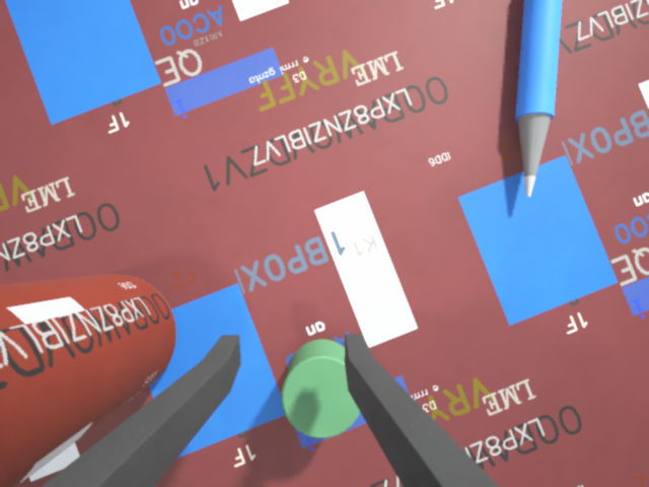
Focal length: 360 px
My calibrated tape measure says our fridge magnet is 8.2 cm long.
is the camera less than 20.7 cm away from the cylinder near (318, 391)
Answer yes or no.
Yes.
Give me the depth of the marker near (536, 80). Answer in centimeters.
18.8
